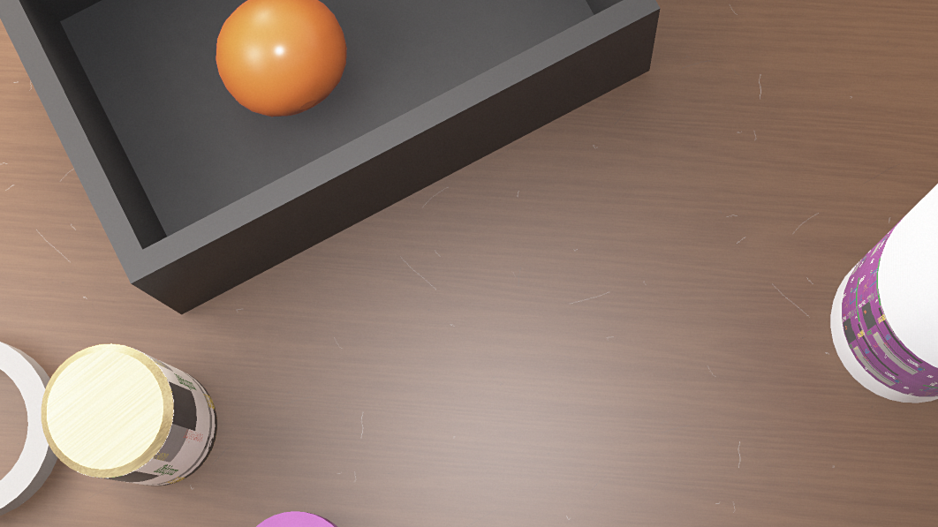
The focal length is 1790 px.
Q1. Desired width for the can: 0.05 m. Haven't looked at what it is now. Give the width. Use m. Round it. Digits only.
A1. 0.06

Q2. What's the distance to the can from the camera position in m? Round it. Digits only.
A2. 0.88

